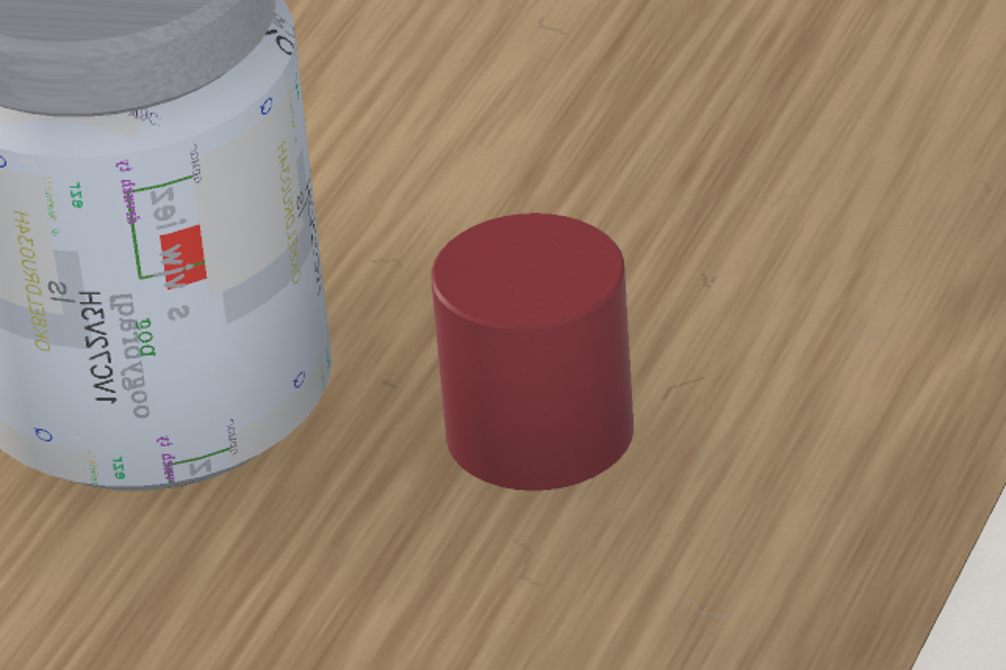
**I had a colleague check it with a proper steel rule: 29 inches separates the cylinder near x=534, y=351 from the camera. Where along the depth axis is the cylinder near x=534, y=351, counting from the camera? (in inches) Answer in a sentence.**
The cylinder near x=534, y=351 has a depth from the camera of 29 inches.

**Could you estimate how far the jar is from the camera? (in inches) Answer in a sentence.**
The distance between the lens and the jar is 28 inches.

